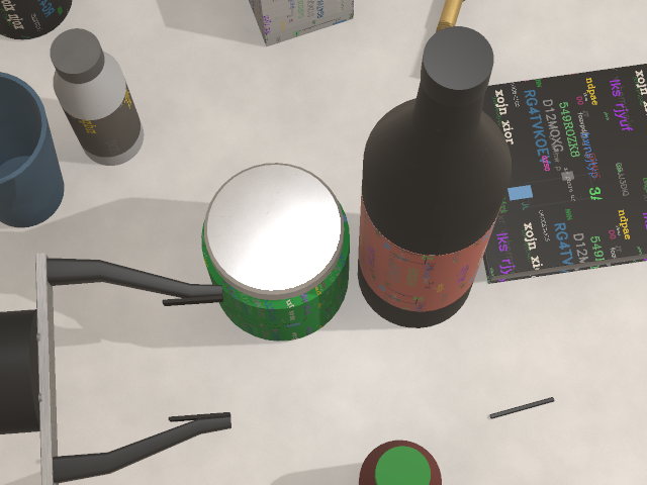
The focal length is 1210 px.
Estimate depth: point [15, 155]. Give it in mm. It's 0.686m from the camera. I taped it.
686mm

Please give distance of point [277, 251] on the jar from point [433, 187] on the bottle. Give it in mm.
117mm

